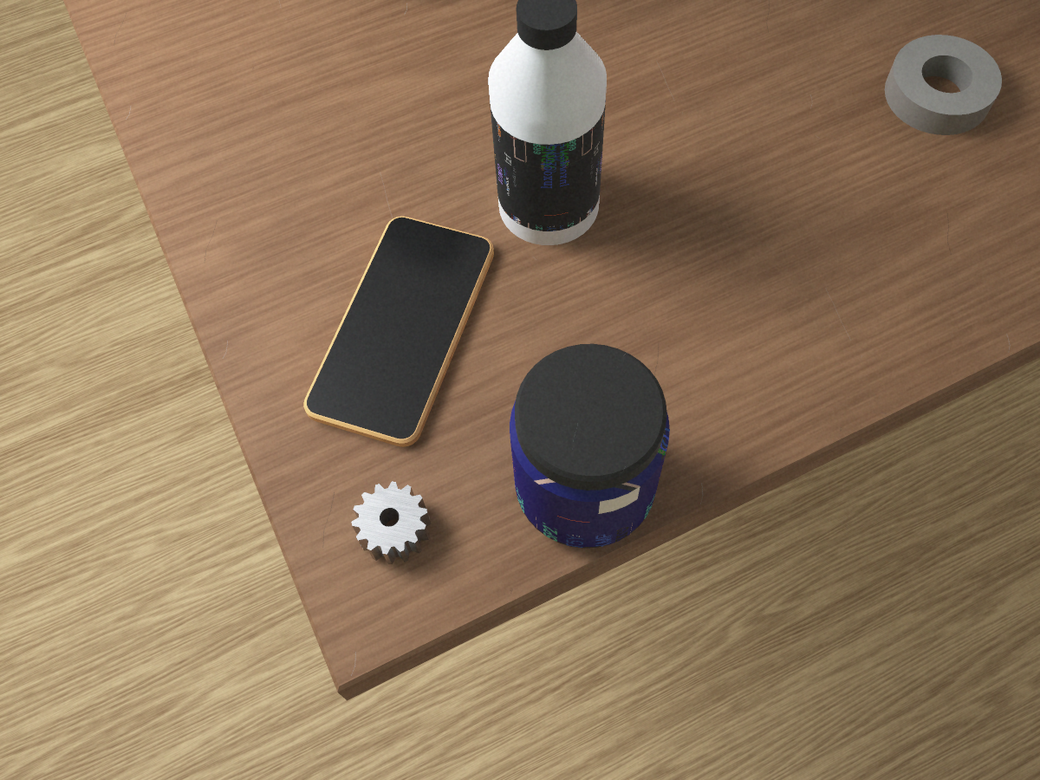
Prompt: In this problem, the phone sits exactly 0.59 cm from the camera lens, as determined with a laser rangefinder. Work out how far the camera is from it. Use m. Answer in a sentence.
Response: I think there's been a mix-up: it looks like 0.59 meters, not 0.59 cm.

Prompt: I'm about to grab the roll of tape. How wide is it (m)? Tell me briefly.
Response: Close to 0.066 meters.

